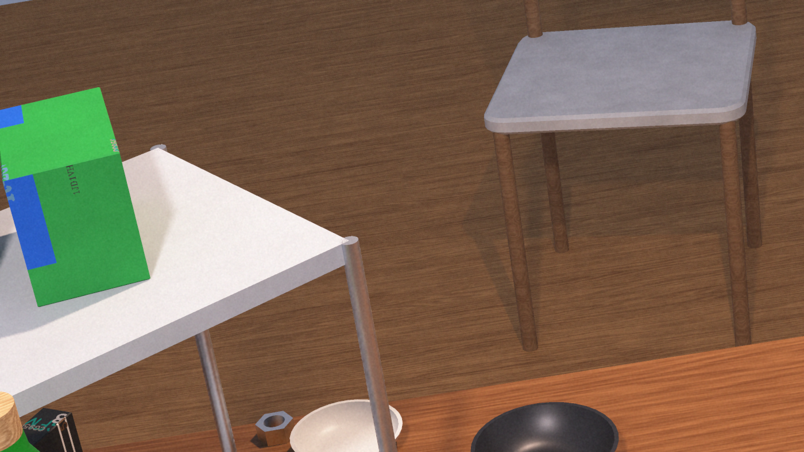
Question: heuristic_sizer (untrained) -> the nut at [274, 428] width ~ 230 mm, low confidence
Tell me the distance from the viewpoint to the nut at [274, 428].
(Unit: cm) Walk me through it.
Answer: Physical size ~ 2.9 cm
Endpoints: (257, 431), (294, 425)
Size in pixels = sqrt((294 - 257)**2 + (431 - 425)**2) = 37 px
Focal length ~ 1680 px
Depth = focal length * physical size / size in pixels = 1680 * 2.9 / 37 = 131.7 cm
